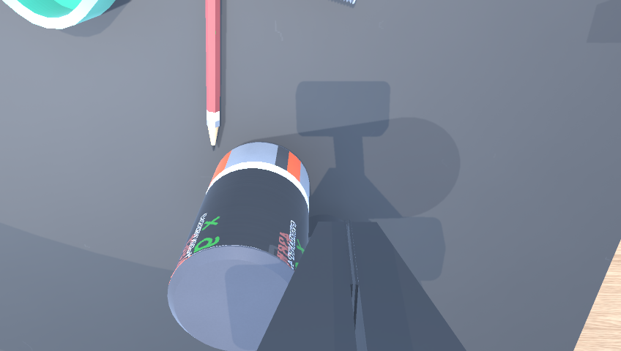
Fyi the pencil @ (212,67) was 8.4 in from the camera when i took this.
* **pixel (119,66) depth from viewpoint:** 8.6 in.
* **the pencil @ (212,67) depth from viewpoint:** 8.4 in.
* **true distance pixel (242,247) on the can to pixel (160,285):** 6 in.
